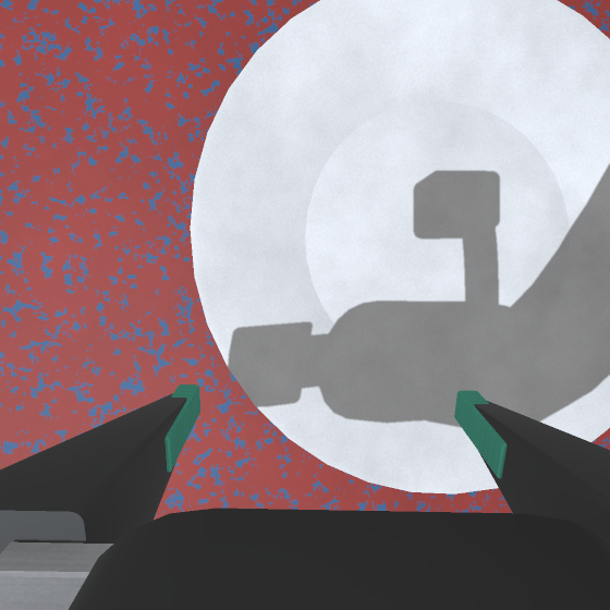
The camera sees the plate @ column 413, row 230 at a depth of 19 cm.
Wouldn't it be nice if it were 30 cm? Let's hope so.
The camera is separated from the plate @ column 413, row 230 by 19 cm.
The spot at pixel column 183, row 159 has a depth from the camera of 18 cm.
